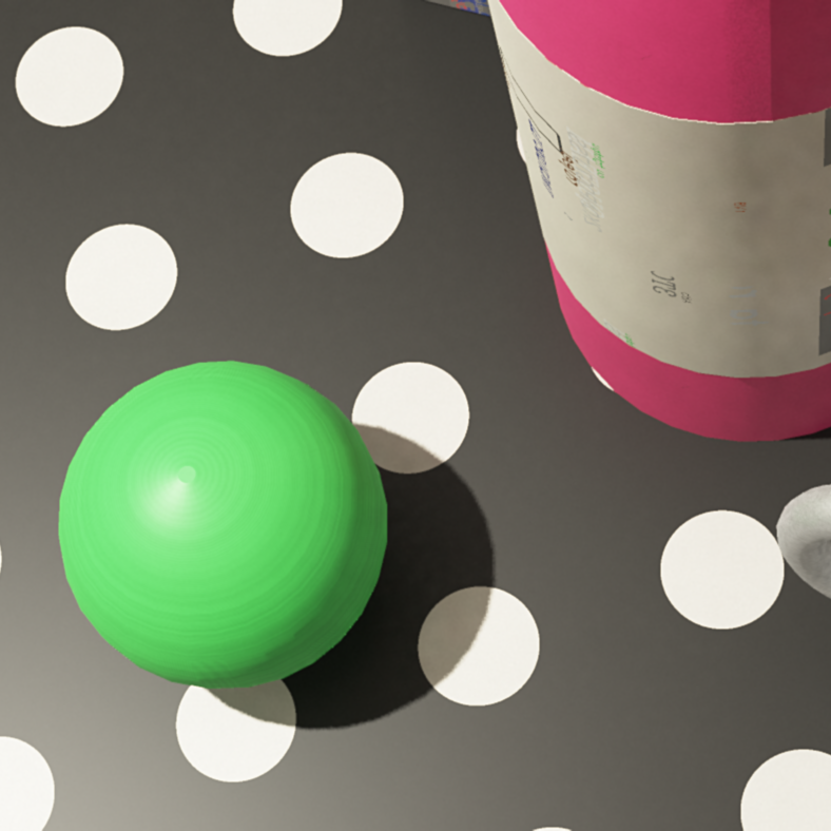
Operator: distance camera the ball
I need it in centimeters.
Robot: about 47.6 cm
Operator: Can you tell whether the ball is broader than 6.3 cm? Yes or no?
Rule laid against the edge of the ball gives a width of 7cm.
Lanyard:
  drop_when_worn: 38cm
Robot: yes
